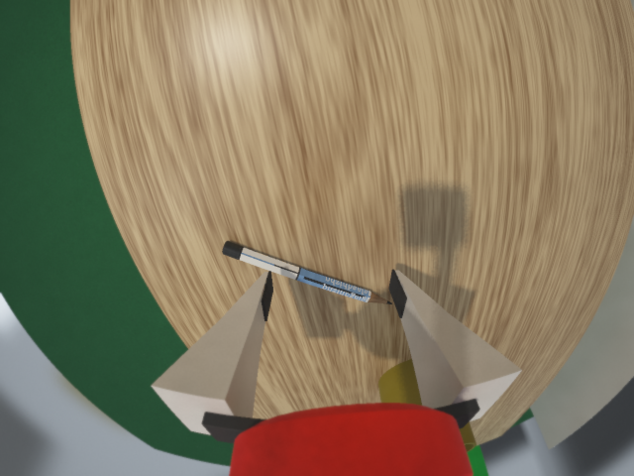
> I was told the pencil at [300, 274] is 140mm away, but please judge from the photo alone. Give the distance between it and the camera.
approximately 177mm
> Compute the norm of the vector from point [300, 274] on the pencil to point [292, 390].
approximately 178mm
